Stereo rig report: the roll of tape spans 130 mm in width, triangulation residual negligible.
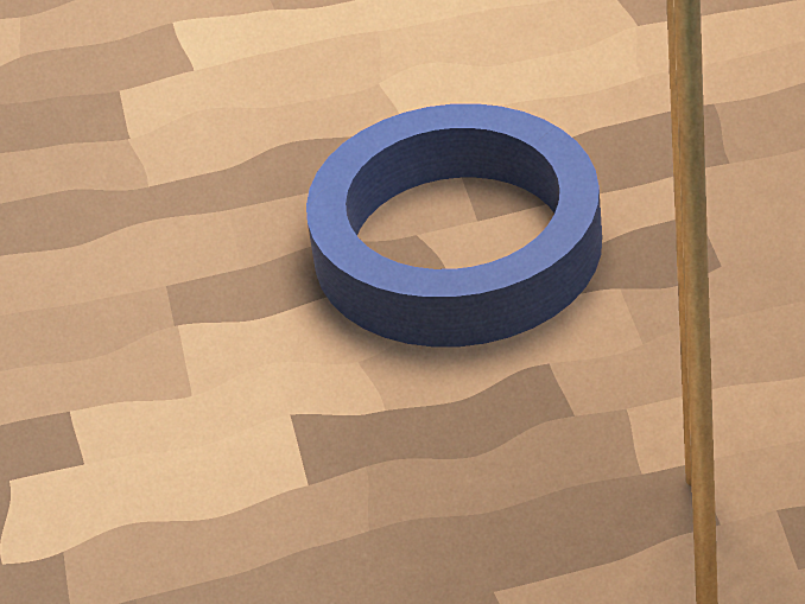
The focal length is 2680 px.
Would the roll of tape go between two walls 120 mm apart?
No.

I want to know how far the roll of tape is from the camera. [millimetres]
1169 mm.

